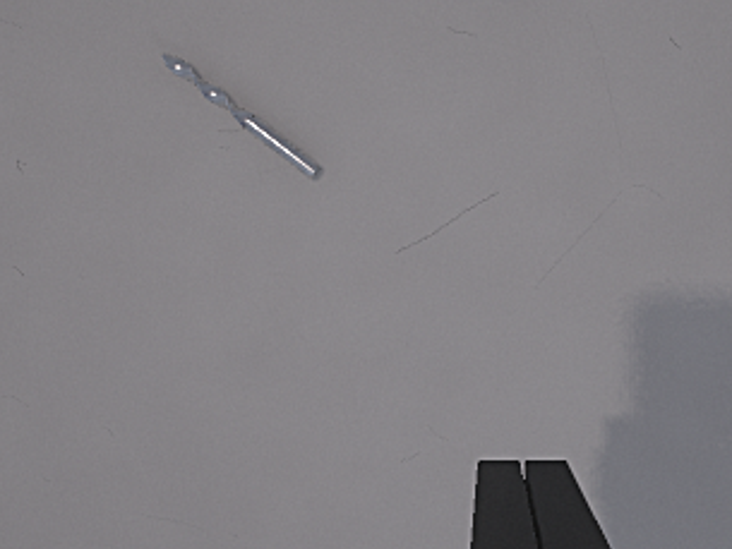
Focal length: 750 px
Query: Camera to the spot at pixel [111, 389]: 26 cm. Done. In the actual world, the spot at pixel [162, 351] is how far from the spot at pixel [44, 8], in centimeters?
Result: 11.1 cm.
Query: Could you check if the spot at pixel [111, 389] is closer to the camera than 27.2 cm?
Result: Yep.
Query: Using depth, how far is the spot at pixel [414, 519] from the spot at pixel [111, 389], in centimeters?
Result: 11 cm.
